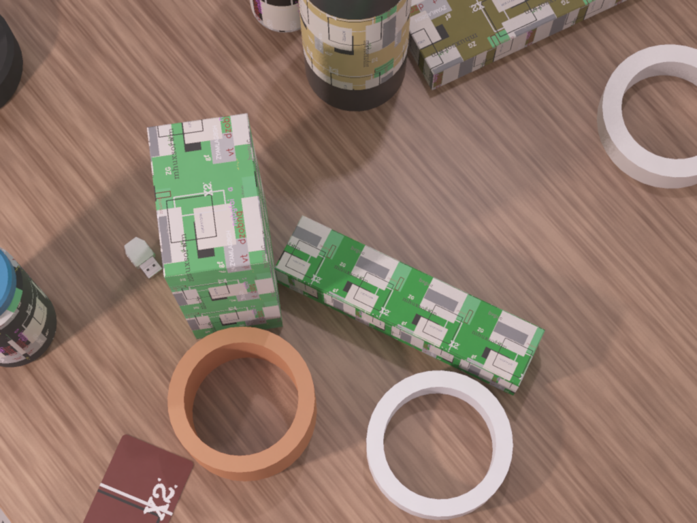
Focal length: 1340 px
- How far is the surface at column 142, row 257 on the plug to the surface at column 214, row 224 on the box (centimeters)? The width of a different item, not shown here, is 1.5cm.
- approx. 17.4 cm
